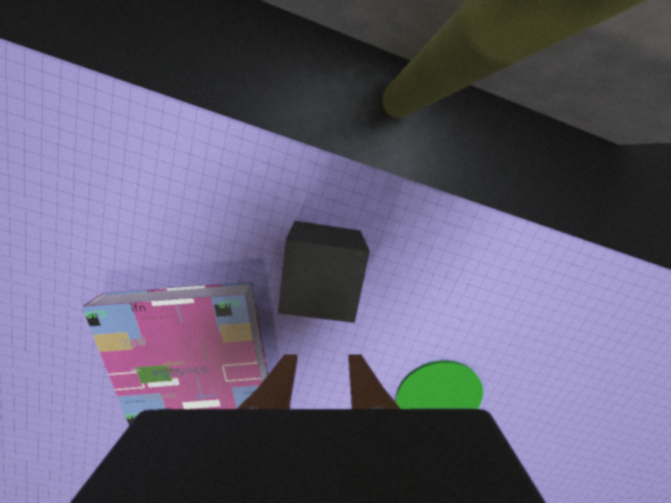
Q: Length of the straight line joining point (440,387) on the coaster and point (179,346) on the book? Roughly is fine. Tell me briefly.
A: Straight line: 24 cm.
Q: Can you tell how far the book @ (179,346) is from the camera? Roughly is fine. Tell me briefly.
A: 23 cm or so.
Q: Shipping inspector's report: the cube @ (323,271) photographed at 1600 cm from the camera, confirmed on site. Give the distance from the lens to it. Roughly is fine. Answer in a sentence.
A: Roughly 18 cm. The 1600 cm figure must have the wrong number or unit.
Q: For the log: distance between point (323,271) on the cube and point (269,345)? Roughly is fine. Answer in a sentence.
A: I'd say 12 cm.
